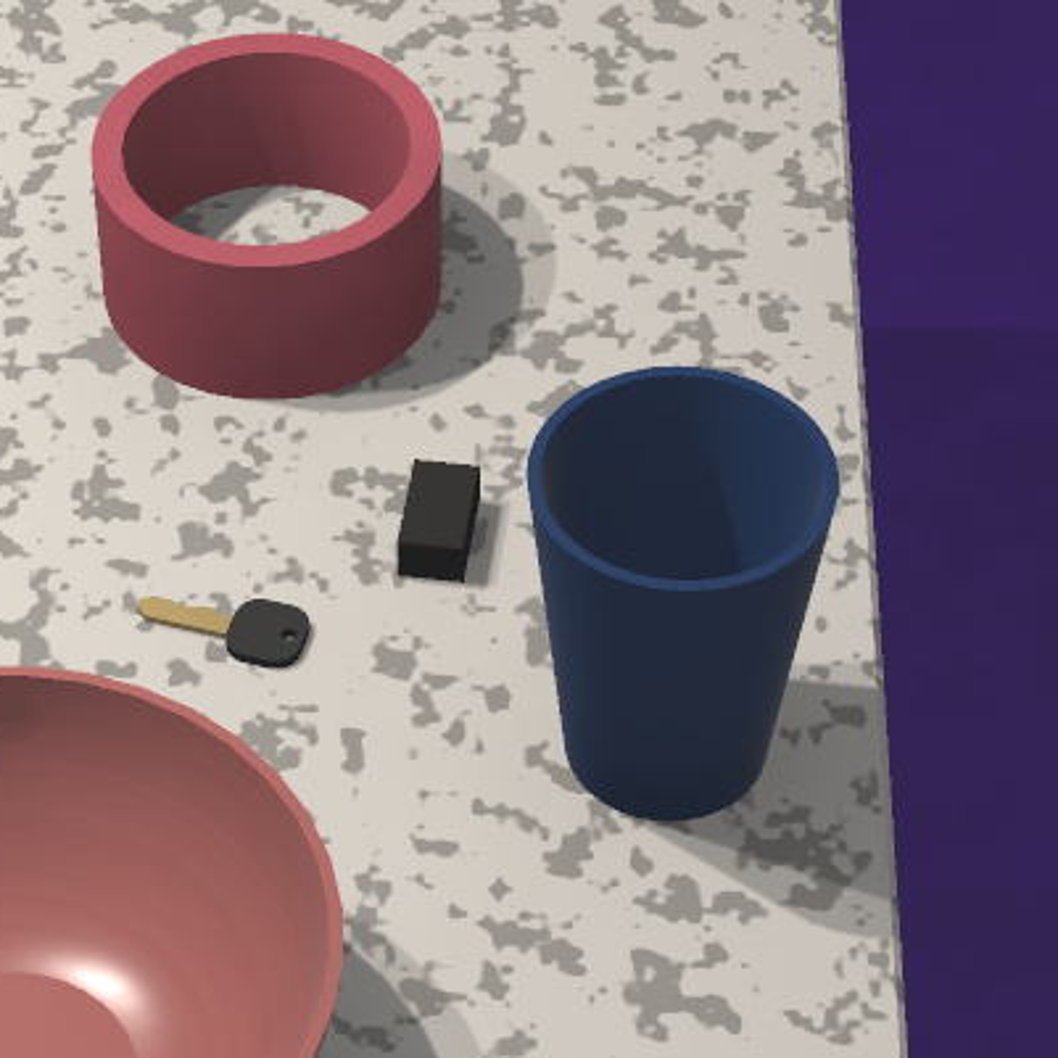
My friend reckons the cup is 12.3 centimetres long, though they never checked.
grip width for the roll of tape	9 centimetres.
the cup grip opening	6.2 centimetres.
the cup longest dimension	10.7 centimetres.
